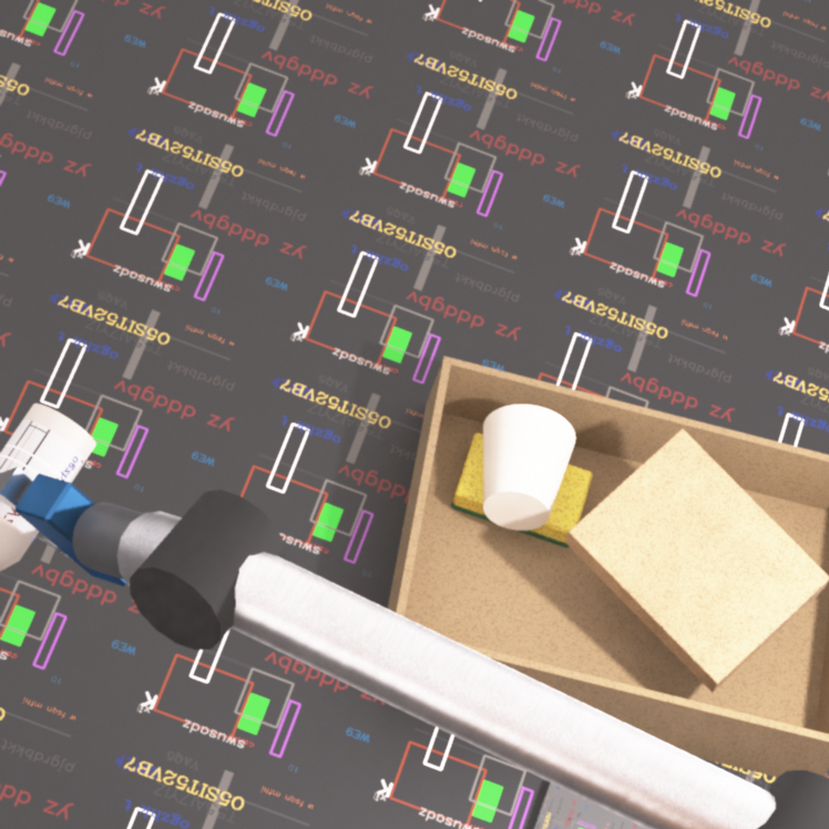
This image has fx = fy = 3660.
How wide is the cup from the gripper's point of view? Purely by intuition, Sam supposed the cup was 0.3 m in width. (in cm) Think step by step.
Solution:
Distance from the camera ≈ 323.5 cm
Edges: (483, 467), (565, 467)
Size in pixels = 565 - 483 = 82 px
True size = distance from the camera * size in pixels / focal length = 323.5 * 82 / 3660 = 7.2 cm
